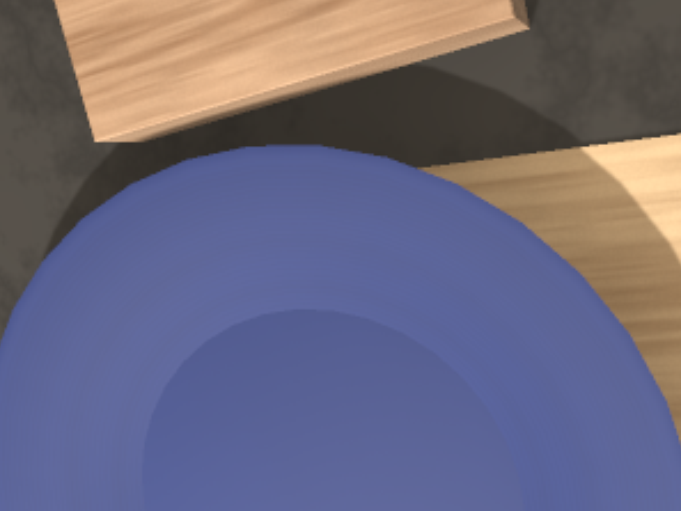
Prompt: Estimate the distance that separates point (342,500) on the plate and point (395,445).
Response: About 2.5 cm

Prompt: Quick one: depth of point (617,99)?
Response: About 22.7 cm

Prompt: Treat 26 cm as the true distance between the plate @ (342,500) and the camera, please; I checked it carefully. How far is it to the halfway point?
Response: 13 cm

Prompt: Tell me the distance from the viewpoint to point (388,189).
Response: About 22.8 cm

